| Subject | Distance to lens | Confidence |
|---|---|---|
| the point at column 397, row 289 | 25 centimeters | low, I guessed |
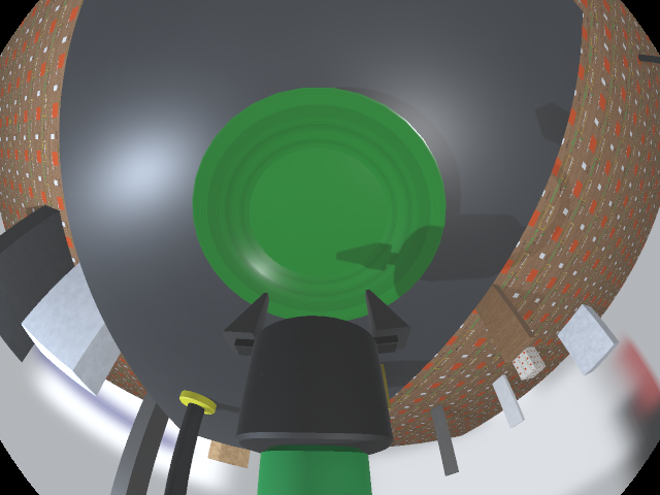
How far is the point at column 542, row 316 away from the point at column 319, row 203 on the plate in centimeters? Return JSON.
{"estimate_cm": 250}

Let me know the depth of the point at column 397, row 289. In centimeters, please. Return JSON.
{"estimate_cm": 21}

